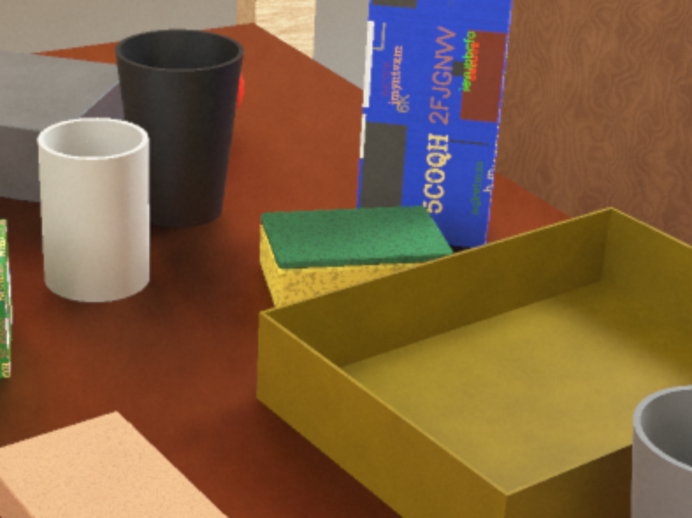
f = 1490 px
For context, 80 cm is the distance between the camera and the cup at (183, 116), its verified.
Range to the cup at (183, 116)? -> 80 cm.
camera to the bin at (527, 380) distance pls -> 70 cm.
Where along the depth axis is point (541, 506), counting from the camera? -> 56 cm.
